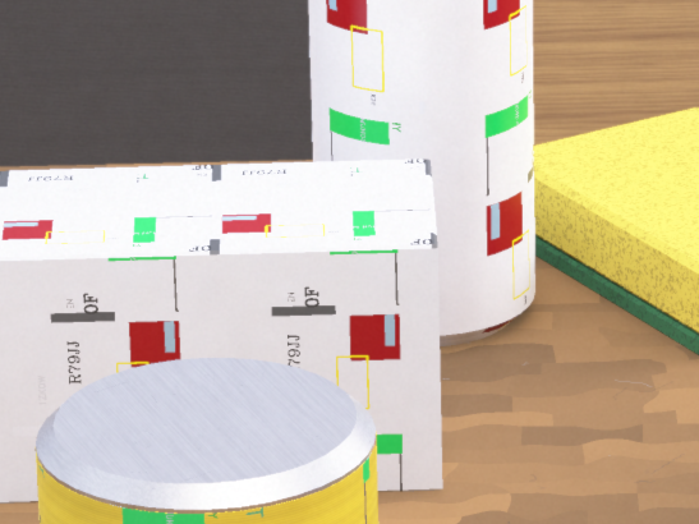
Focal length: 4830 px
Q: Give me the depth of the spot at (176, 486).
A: 102 cm from the camera.
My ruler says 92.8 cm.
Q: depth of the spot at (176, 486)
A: It's 92.8 cm away.
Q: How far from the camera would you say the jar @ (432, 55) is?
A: The camera is 119.8 cm from the jar @ (432, 55).
